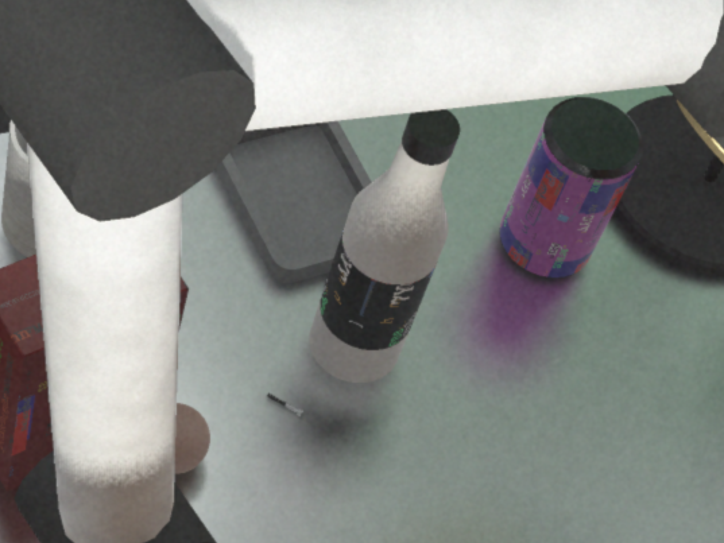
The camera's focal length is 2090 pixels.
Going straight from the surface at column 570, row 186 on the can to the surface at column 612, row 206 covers 44 mm.
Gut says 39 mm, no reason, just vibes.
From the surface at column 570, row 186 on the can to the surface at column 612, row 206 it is 44 mm.
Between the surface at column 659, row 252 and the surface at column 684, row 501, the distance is 190 mm.
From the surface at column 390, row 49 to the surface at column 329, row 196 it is 674 mm.
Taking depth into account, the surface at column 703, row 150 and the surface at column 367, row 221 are 364 mm apart.
